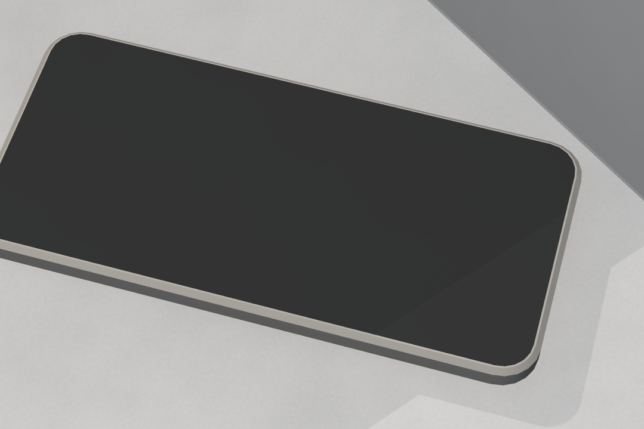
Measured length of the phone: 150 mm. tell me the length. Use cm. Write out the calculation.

Actual size ≈ 15.0 cm (as stated)
There's nothing to calculate: the length is 15.0 cm.
